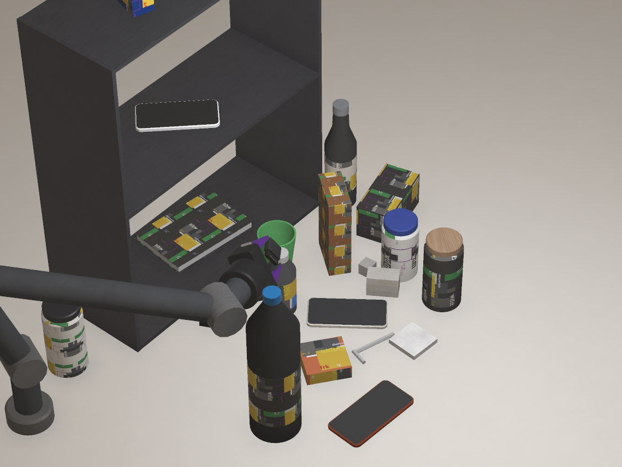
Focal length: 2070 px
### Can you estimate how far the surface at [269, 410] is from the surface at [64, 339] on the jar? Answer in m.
0.38 meters

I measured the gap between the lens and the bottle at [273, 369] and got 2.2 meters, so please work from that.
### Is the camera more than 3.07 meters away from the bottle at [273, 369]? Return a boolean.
false

